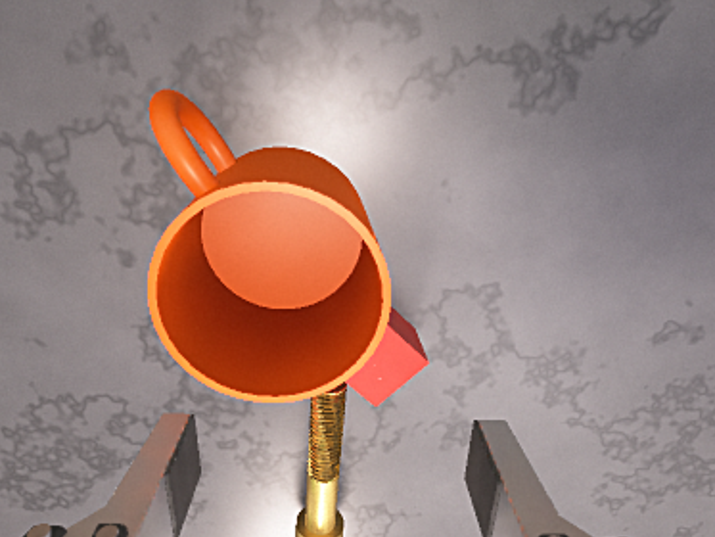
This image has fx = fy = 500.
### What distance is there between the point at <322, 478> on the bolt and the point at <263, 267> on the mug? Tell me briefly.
The distance is about 130 millimetres.

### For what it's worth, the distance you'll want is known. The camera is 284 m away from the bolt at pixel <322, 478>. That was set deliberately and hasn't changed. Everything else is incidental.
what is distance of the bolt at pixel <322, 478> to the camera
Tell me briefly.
That 284 m doesn't fit this picture. I'd estimate 284 millimetres.

